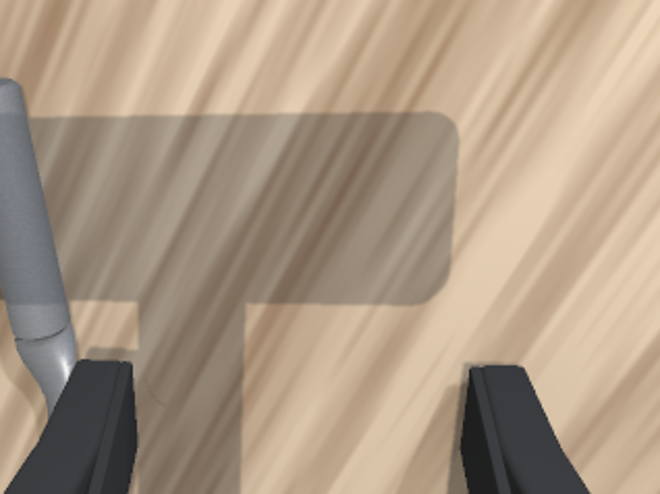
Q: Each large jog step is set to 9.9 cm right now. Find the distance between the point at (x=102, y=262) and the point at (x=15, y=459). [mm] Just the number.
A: 50
